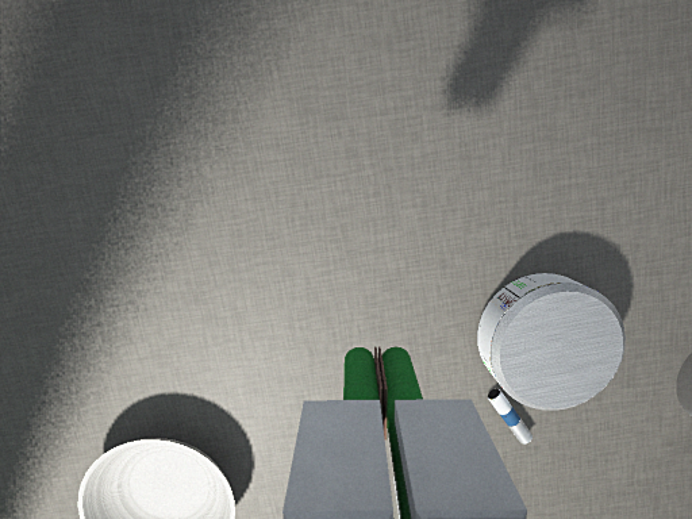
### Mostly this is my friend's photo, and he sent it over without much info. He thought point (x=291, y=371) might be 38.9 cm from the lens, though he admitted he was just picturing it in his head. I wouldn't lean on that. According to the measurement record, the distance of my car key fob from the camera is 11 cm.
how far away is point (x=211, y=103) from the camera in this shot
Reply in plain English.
Seen from the camera, point (x=211, y=103) lies at a depth of 26.7 cm.

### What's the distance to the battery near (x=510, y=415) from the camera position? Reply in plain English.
The battery near (x=510, y=415) has a depth from the camera of 30.3 cm.

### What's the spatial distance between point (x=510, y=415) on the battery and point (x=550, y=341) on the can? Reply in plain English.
In the real scene, point (x=510, y=415) on the battery and point (x=550, y=341) on the can are separated by 7 cm, point to point.

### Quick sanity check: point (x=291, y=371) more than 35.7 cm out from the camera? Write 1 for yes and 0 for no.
0

